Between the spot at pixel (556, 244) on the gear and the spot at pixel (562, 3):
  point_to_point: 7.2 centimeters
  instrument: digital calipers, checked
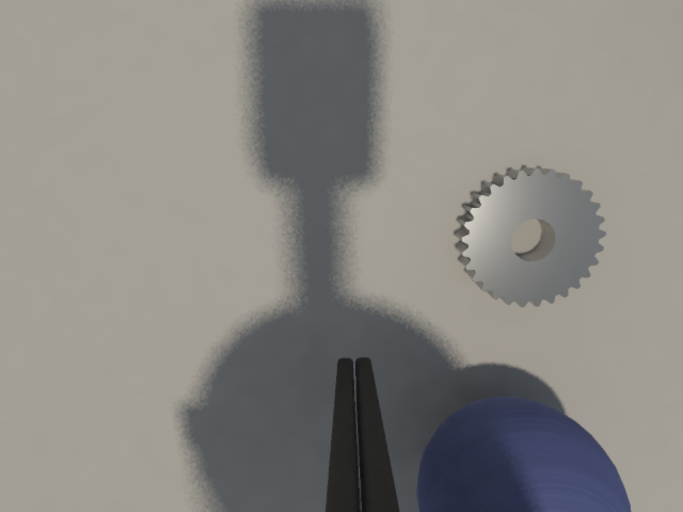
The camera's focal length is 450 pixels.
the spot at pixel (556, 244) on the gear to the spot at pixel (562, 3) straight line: 7.2 centimeters
